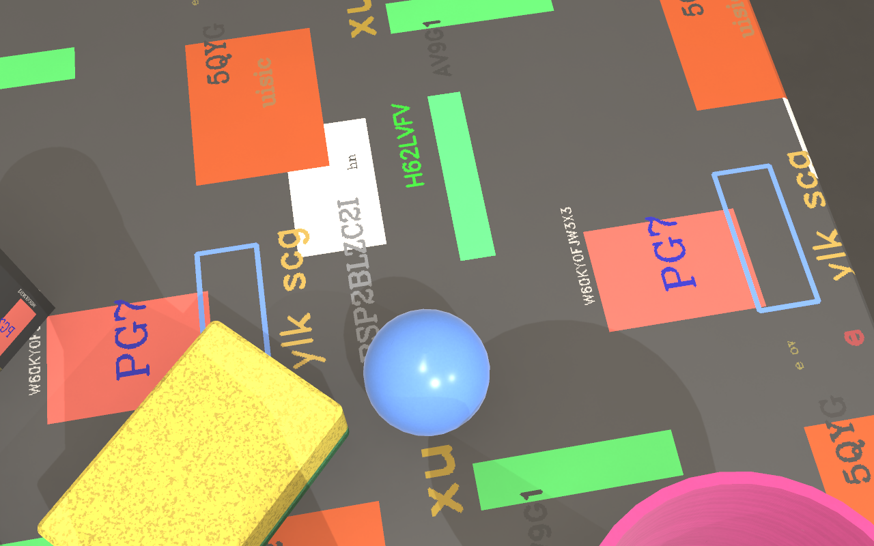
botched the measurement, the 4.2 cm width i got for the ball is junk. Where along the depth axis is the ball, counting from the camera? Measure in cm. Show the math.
Real size ≈ 4.1 cm
Endpoints: (363, 372), (489, 372)
Size in the image = 489 - 363 = 126 px
Focal length ≈ 980 px
Distance = focal length · real size / size in the image = 980 · 4.1 / 126 = 31.9 cm
